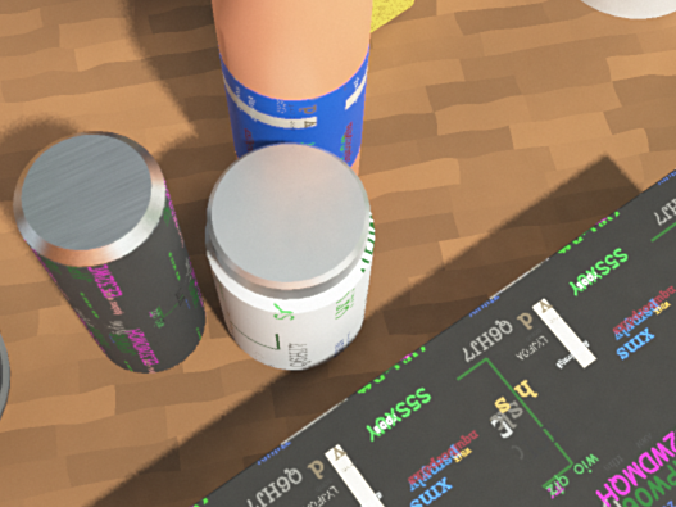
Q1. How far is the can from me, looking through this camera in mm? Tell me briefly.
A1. 310 millimetres or so.

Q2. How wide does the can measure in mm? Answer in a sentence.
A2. My estimate is 50 millimetres.

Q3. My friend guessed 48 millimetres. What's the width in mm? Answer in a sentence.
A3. I'd say 50 millimetres.

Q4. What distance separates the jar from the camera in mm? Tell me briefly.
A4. Maybe 344 millimetres.

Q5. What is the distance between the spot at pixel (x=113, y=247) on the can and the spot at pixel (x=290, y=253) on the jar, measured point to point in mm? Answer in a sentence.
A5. The distance is about 68 millimetres.

